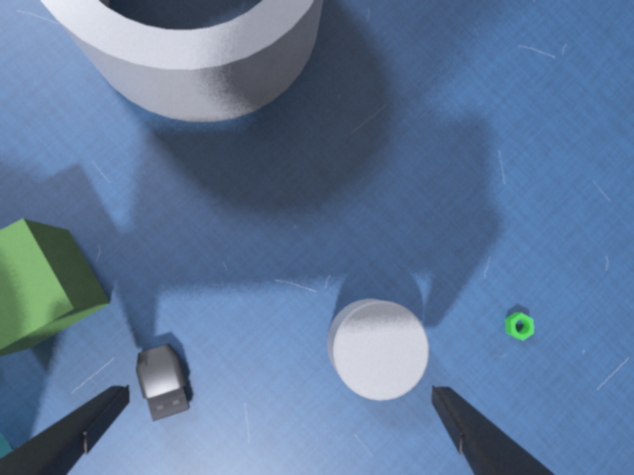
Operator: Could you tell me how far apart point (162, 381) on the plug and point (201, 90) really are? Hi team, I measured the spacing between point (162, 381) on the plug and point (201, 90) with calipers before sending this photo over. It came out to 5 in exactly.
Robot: 5 in
